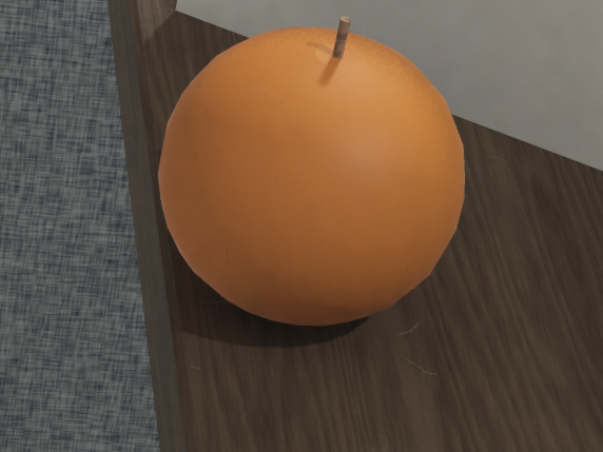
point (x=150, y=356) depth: 705 mm
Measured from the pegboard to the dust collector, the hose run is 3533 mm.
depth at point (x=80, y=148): 1589 mm
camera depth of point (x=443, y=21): 764 mm
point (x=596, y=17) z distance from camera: 745 mm
